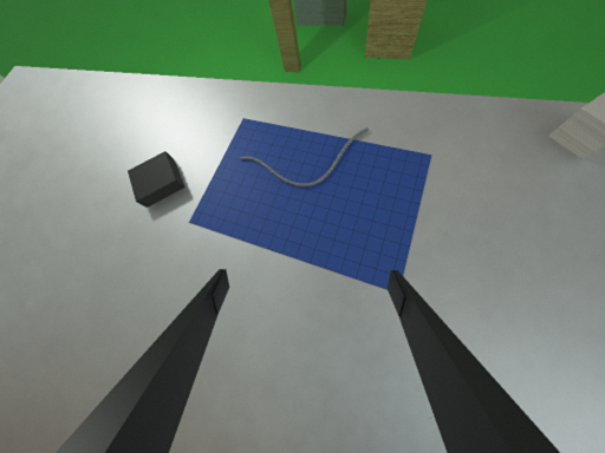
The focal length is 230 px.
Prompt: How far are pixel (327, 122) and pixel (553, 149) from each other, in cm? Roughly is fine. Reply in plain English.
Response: About 36 centimetres apart.

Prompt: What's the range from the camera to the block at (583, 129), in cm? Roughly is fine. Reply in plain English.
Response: About 33 centimetres from the camera.

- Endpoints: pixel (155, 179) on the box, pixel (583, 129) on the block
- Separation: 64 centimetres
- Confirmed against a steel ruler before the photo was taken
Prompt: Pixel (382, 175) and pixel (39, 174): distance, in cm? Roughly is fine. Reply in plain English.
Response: It comes to 68 centimetres.

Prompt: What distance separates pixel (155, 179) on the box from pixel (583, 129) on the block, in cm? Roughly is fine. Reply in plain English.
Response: Straight line: 64 centimetres.

